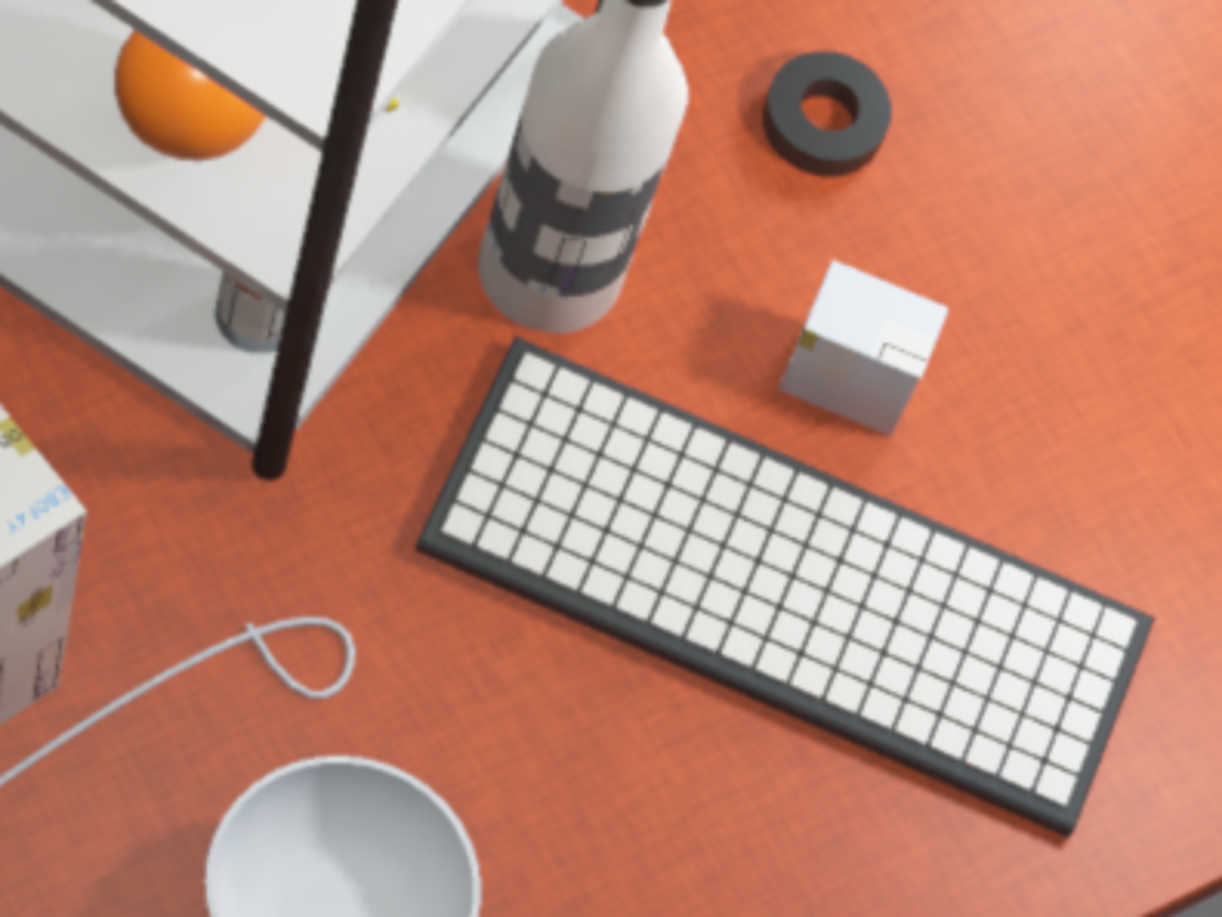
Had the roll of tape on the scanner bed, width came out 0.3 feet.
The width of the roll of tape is 0.3 feet.
